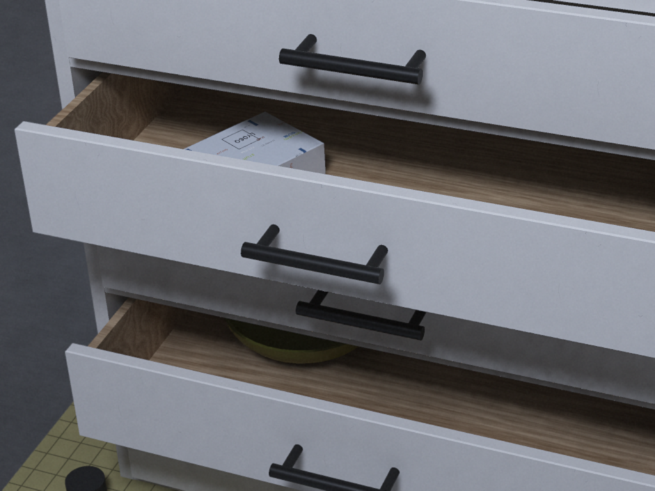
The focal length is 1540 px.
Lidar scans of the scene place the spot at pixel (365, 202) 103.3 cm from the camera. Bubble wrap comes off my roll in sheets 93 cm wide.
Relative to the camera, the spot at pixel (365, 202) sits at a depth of 103.3 cm.
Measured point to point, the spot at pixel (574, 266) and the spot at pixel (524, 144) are 26.3 cm apart.
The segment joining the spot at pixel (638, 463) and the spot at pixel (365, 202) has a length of 36.9 cm.
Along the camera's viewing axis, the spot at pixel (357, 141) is 125.7 cm out.
